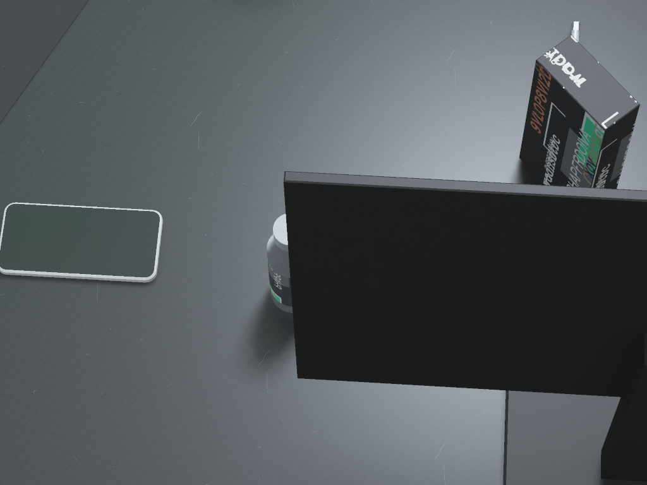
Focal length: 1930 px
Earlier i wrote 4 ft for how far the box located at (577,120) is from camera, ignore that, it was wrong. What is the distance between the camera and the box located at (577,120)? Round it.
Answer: ~5 ft
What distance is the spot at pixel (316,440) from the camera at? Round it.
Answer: ~5 ft
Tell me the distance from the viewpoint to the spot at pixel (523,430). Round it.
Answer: ~5 ft
